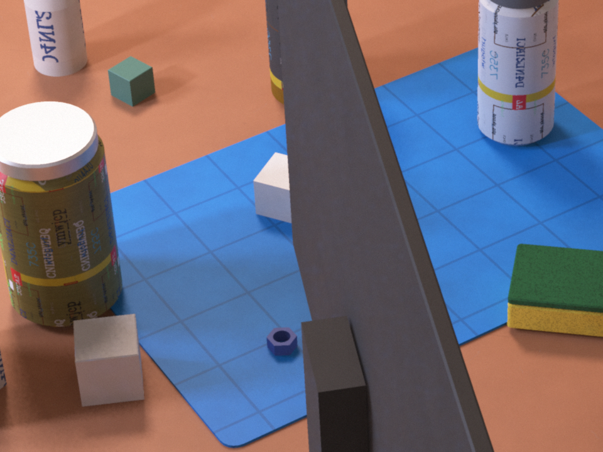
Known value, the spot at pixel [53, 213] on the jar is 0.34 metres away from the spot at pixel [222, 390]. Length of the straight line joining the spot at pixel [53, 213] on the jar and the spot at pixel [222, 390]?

0.34 metres

